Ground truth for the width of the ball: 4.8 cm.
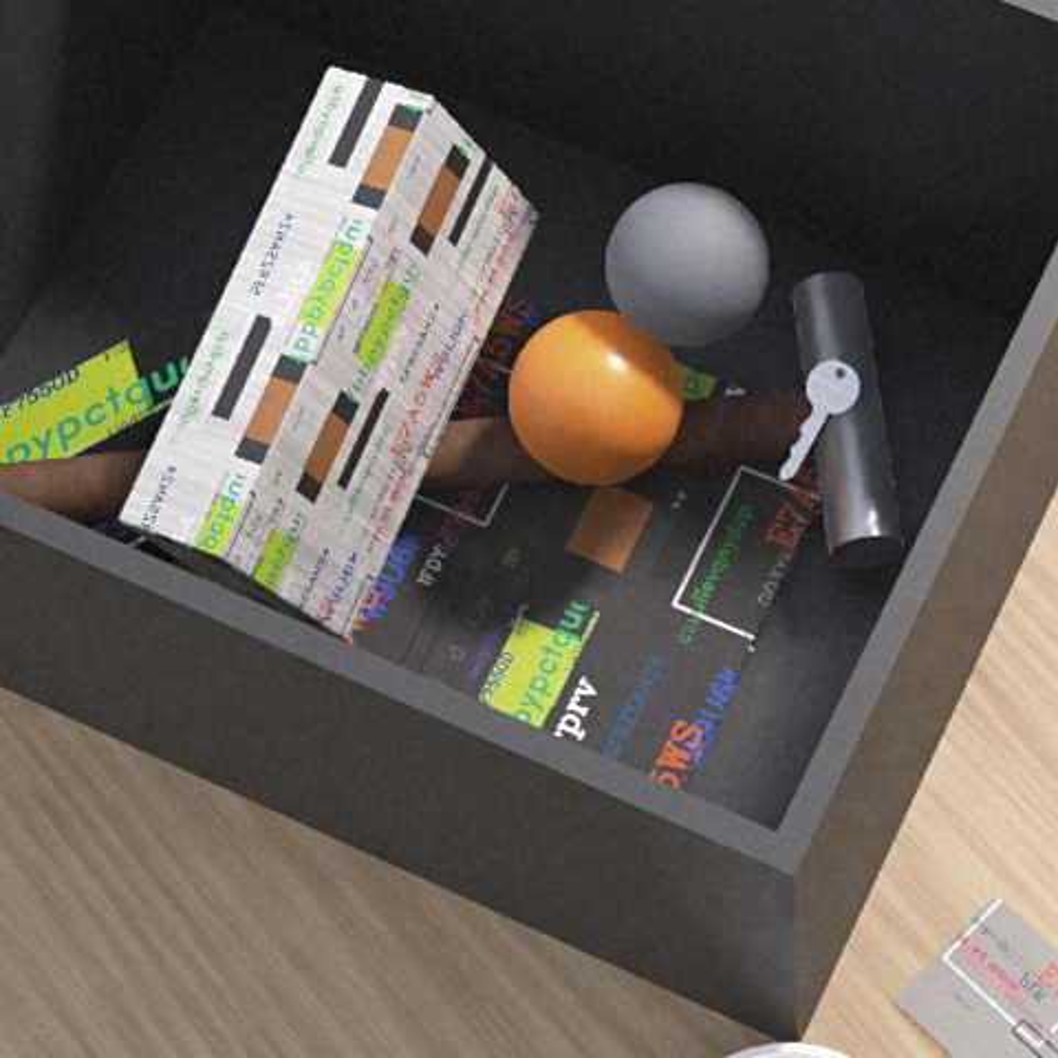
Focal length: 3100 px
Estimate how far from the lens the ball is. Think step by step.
Real span ≈ 4.8 cm (from the question)
Edges: (607, 265), (768, 265)
Apparent span = 768 - 607 = 161 px
Distance = focal length * real span / apparent span = 3100 * 4.8 / 161 = 92.4 cm
